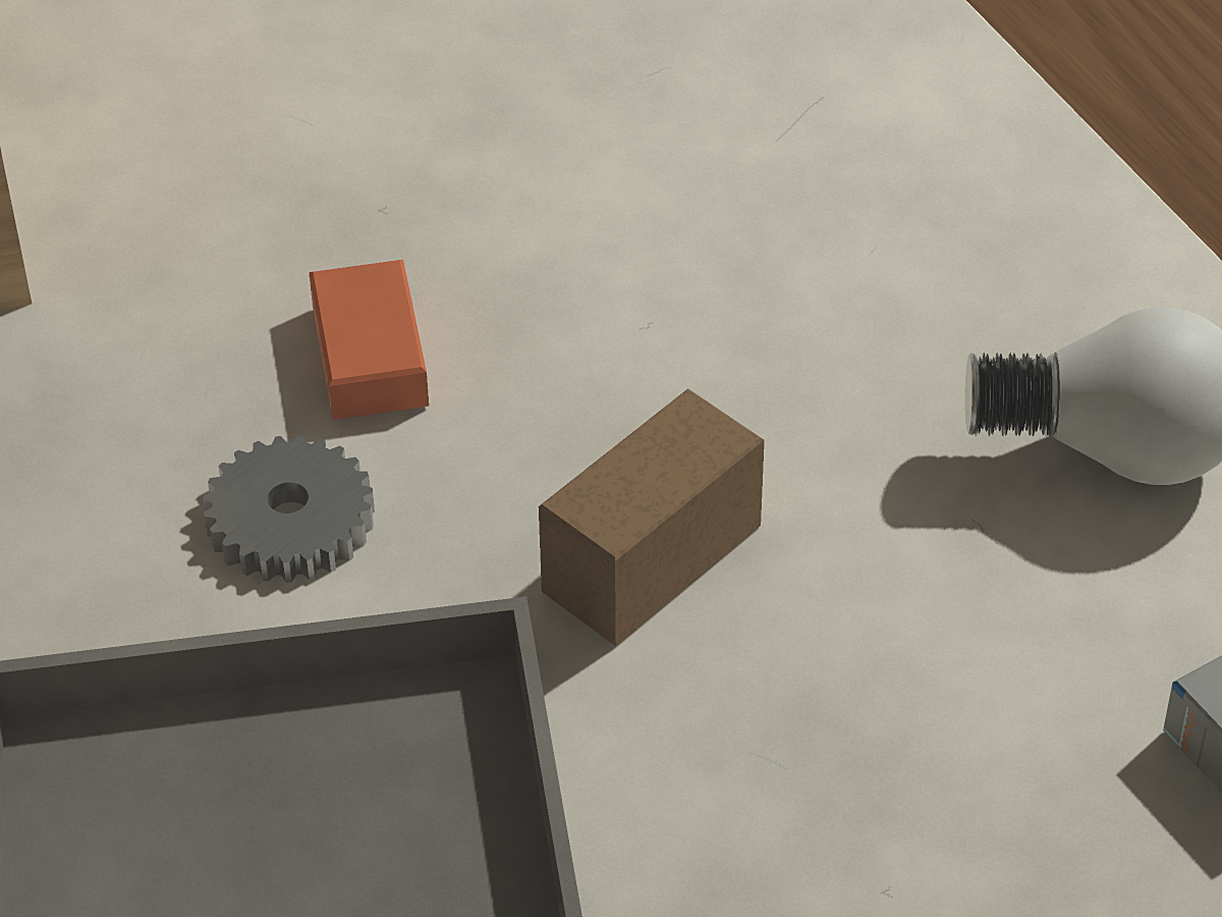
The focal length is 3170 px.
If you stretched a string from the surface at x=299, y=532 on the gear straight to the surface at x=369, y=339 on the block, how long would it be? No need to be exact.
0.07 metres
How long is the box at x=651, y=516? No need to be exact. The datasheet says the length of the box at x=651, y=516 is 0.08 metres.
0.08 metres
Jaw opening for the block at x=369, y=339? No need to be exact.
0.03 metres
